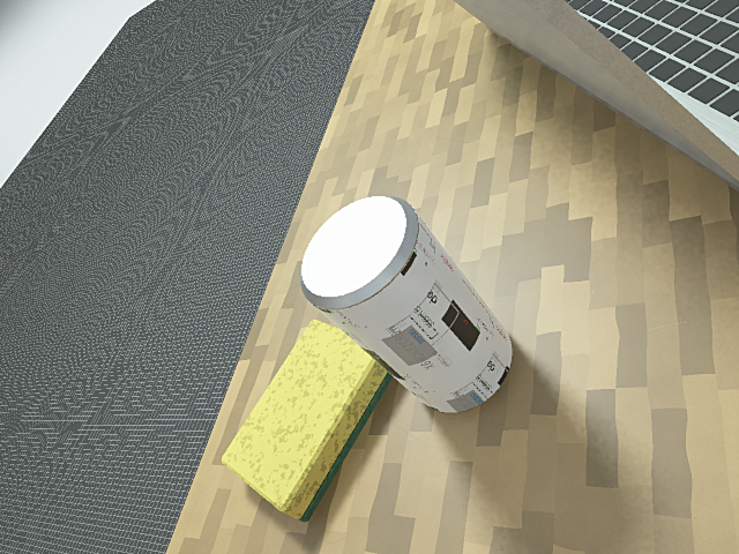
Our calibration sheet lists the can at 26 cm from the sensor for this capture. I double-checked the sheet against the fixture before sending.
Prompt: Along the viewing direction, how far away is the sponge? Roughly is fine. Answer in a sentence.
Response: It's 36 cm away.

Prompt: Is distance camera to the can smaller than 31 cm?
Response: yes

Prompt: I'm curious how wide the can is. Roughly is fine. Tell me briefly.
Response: 6 cm

